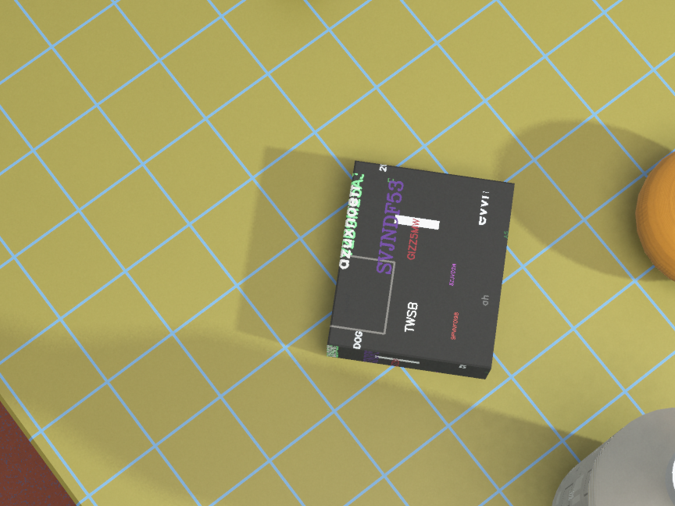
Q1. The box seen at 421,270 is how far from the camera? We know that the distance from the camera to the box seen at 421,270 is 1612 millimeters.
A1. The box seen at 421,270 sits 1612 millimeters from the camera.

